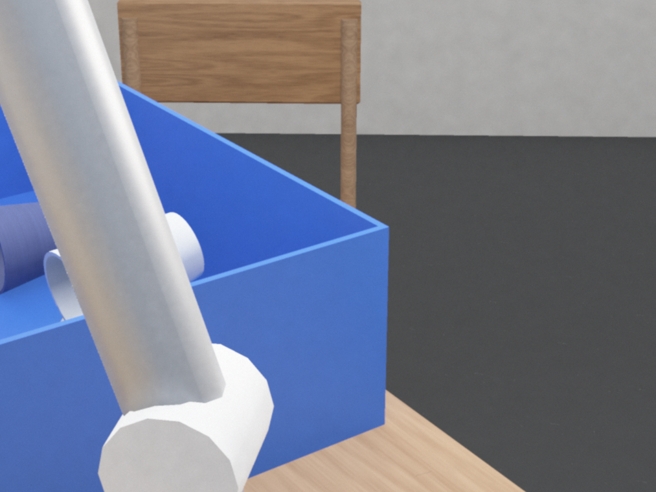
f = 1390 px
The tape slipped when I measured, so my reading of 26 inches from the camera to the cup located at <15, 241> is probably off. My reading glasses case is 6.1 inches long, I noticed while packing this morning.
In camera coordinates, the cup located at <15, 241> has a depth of 49.2 inches.
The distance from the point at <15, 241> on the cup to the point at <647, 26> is 123.2 inches.
